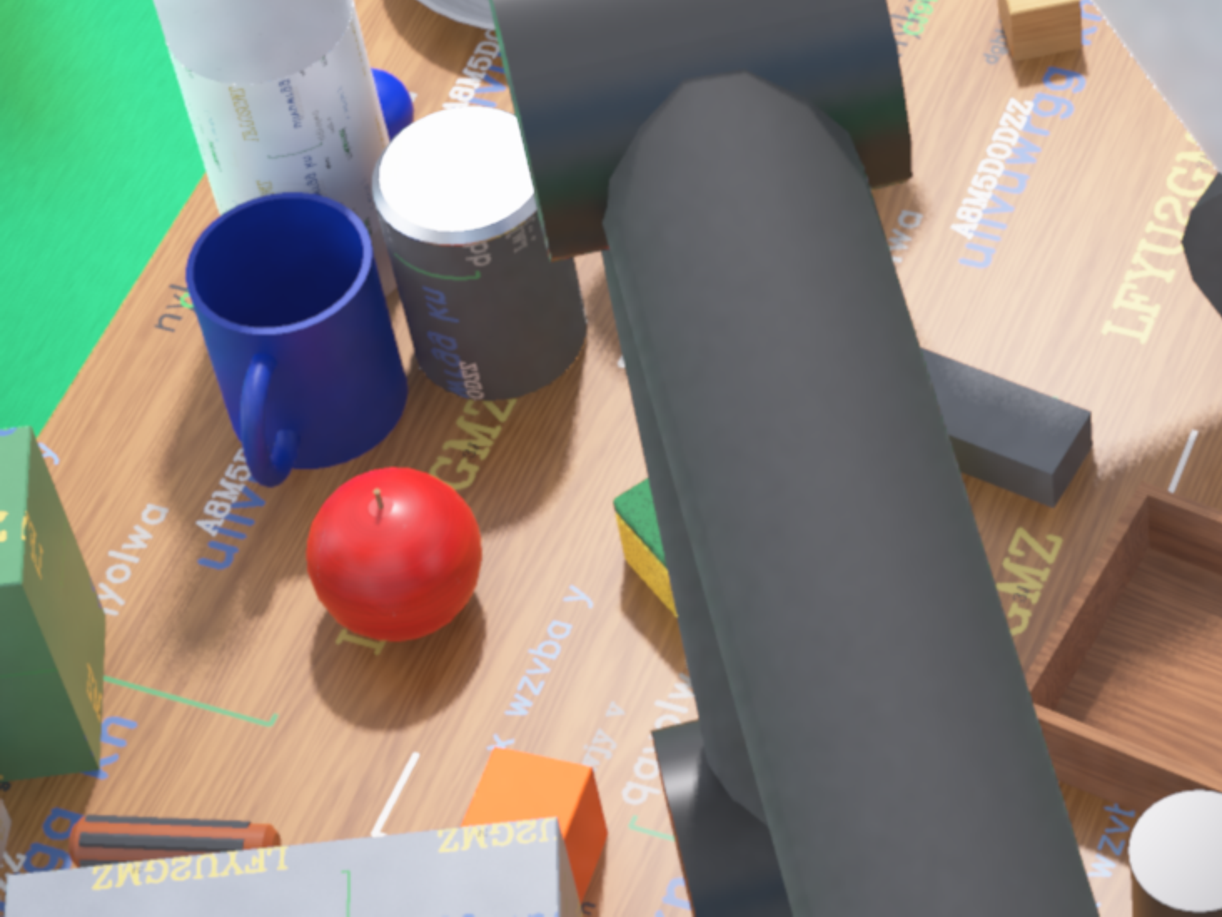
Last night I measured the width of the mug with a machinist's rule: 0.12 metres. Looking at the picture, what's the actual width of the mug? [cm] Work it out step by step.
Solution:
Physical size = 12.0 cm (given)
So the width is 12.0 cm.
